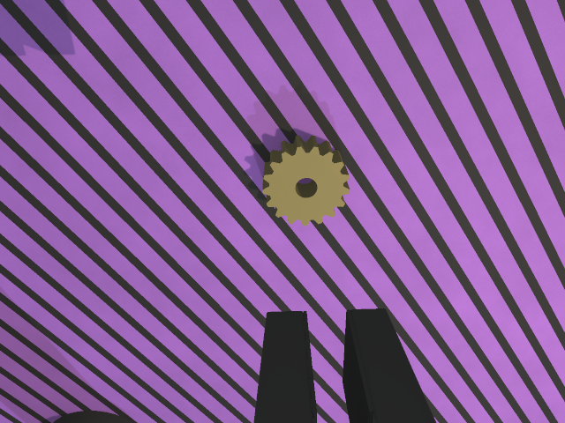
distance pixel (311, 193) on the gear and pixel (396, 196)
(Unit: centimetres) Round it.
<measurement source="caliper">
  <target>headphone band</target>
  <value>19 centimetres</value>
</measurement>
6 centimetres.
